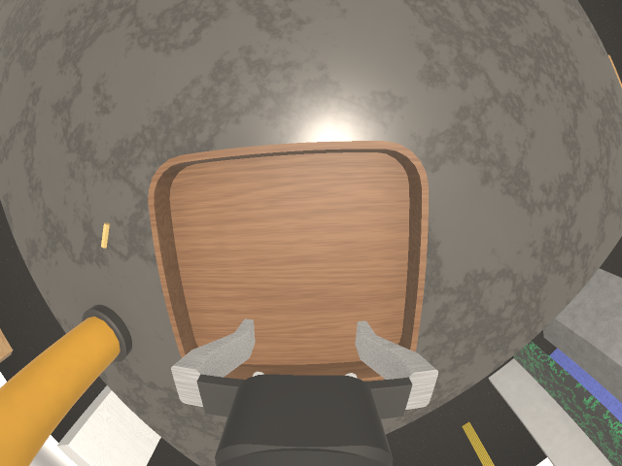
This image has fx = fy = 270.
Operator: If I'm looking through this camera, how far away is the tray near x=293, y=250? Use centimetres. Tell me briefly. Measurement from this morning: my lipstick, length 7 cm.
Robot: The depth of the tray near x=293, y=250 is 28 cm.
